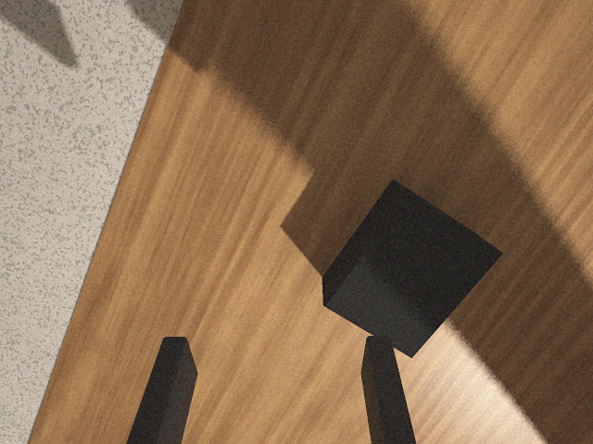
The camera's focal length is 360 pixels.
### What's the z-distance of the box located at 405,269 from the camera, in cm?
18.2 centimetres

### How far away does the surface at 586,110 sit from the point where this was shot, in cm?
19.2 centimetres

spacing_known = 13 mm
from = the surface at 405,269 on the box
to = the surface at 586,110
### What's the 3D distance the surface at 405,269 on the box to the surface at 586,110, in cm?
13 mm can't be right. It looks like about 12.9 centimetres.

